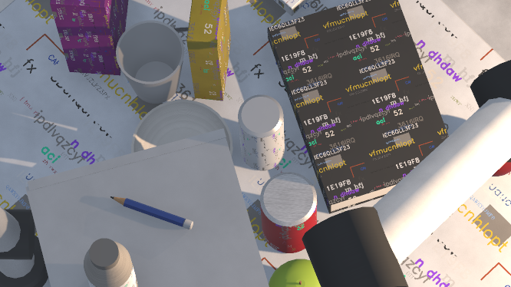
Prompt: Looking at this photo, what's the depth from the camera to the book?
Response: ~2.78 metres

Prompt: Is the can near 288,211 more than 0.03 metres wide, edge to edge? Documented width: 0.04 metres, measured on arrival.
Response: Yes

